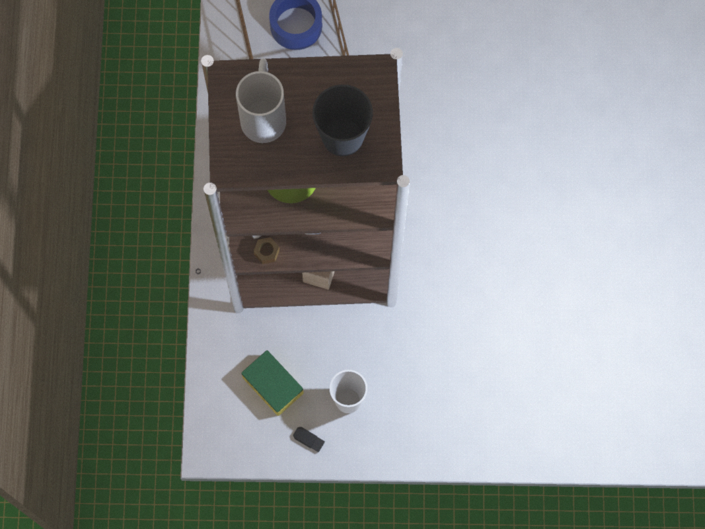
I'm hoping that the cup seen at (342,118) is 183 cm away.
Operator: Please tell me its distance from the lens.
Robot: Estimated at 251 cm.
